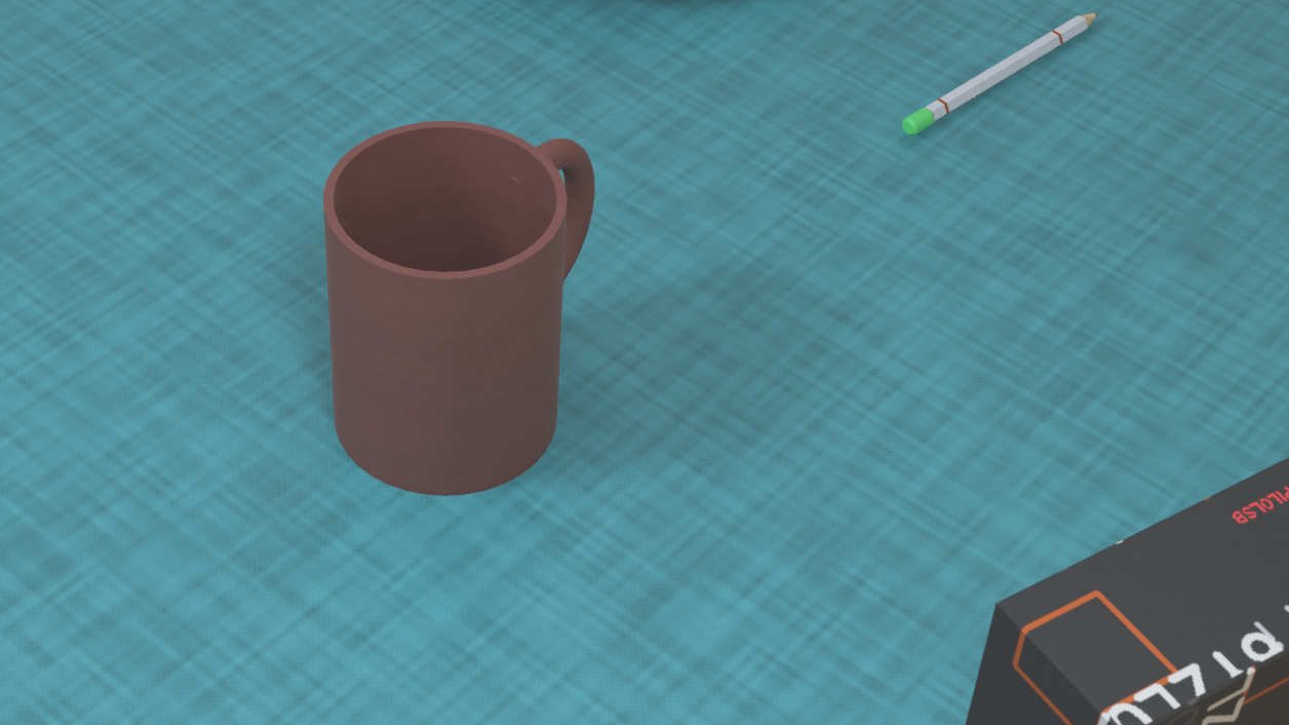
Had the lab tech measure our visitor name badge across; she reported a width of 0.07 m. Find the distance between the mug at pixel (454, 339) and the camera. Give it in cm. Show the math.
True size ≈ 7.2 cm
Edge pixels: (327, 288), (560, 327)
Size in pixels = √((560 - 327)² + (327 - 288)²) = 236 px
Focal length ≈ 2310 px
Depth = focal length × true size / size in pixels = 2310 × 7.2 / 236 = 70.5 cm
